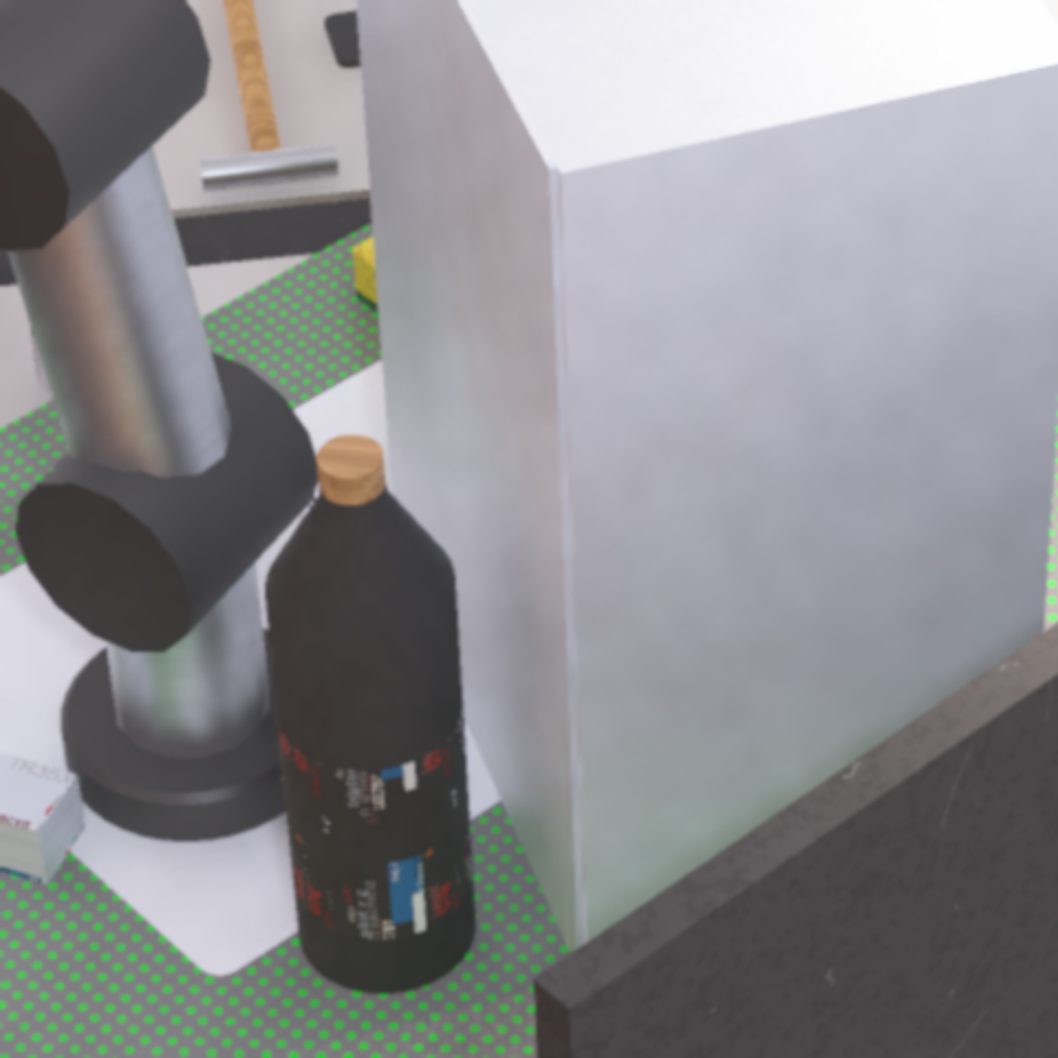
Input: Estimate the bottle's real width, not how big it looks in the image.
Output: about 0.08 m
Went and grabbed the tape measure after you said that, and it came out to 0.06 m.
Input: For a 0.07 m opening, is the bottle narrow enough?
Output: yep
